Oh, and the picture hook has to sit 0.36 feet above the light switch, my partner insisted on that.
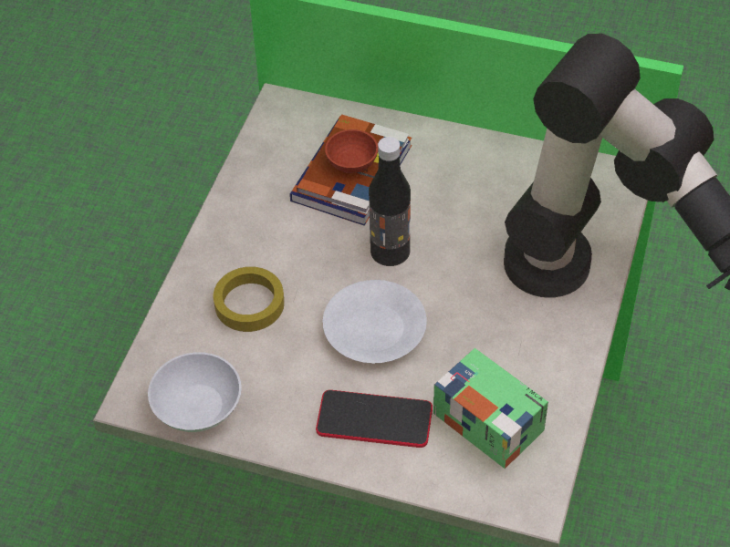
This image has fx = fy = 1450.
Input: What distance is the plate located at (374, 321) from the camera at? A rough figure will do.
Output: It's 7 feet away.
